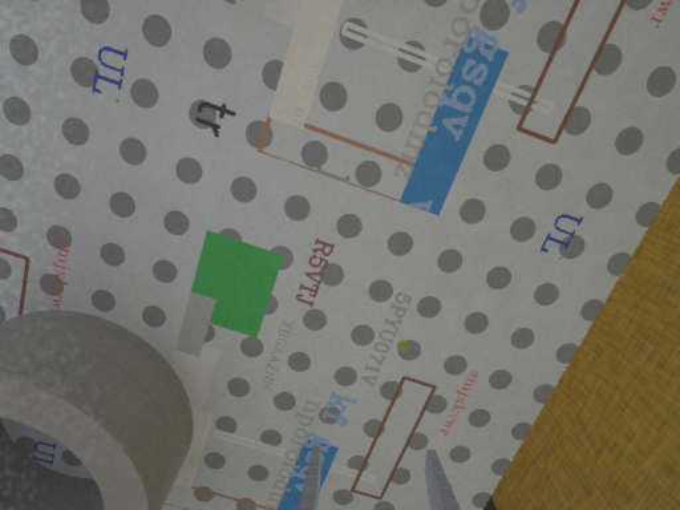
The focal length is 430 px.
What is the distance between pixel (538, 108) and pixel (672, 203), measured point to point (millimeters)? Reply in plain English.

roughly 351 mm

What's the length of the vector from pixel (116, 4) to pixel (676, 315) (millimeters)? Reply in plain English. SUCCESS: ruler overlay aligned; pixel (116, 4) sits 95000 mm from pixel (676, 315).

I think there's been a mix-up: it looks like 449 mm, not 95000 mm.

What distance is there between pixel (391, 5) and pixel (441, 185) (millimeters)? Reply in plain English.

Close to 66 mm.

